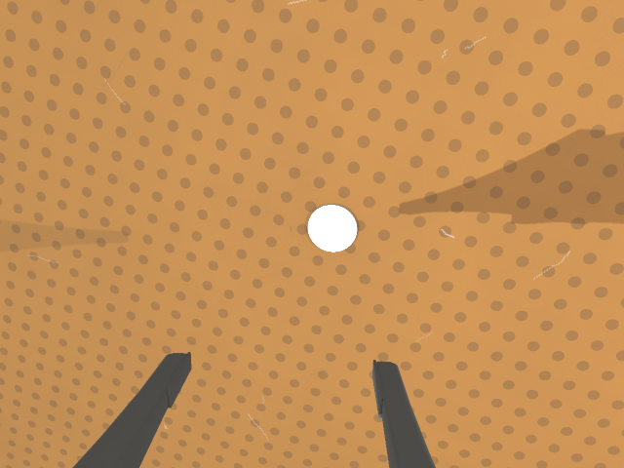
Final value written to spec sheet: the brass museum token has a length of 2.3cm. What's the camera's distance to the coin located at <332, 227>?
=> Around 22.9cm.
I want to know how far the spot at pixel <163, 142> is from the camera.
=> Around 23.3cm.
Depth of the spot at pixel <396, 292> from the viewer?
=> Around 23.7cm.
